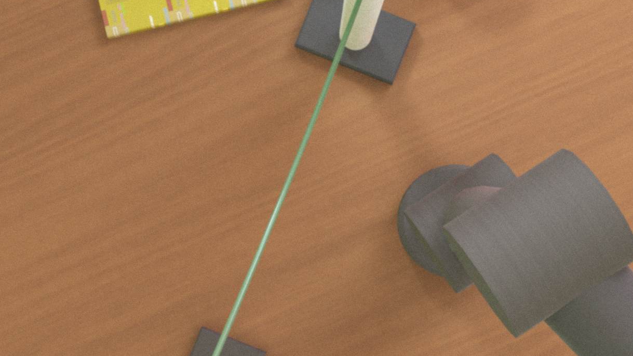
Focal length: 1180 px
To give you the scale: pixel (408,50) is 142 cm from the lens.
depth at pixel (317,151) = 142 cm
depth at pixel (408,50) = 142 cm
